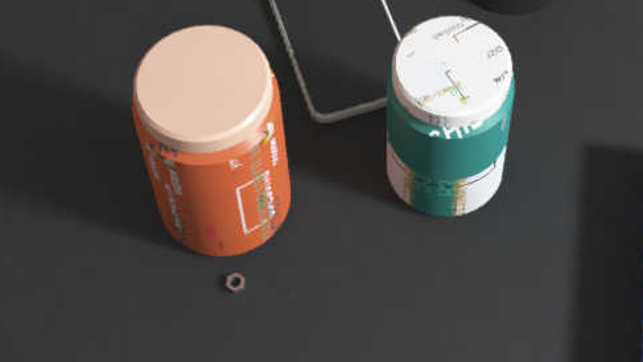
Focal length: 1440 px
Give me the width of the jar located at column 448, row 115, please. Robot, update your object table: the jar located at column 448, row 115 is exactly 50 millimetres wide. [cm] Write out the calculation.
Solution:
True span ≈ 5.0 cm (given)
No estimate is needed, so the answer is 5.0 cm.
